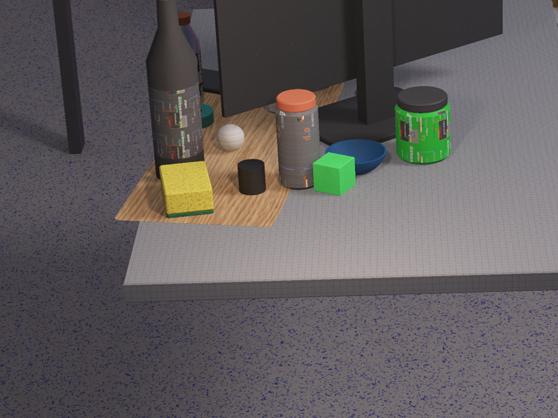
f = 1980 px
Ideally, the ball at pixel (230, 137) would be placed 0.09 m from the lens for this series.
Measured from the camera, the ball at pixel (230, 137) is 3.07 m away.
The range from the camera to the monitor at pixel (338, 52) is 3.09 m.
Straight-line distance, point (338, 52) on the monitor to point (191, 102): 0.27 m.
